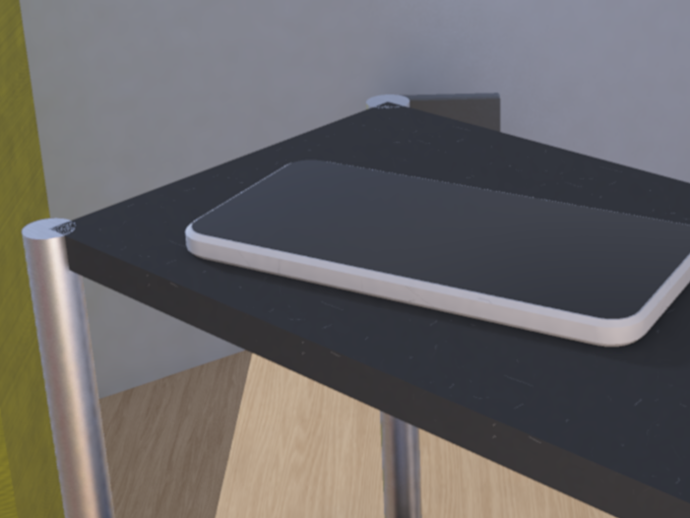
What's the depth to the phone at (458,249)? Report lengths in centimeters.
44.4 centimetres.
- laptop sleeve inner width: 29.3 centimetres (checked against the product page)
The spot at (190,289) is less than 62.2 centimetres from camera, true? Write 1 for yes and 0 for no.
1
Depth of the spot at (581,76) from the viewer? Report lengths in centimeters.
359 centimetres.
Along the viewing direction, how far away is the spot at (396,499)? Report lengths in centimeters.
66.9 centimetres.
